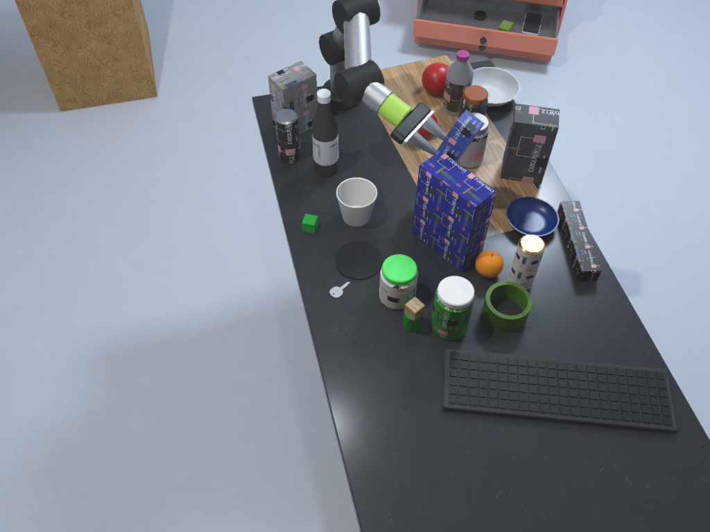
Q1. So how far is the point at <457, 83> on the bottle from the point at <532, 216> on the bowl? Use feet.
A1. 1.3 ft

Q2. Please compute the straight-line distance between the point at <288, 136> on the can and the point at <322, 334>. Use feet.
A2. 1.6 ft

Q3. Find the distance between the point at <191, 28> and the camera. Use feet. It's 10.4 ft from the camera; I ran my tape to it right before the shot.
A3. 10.4 ft

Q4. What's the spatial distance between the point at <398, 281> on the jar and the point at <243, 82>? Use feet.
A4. 5.9 ft

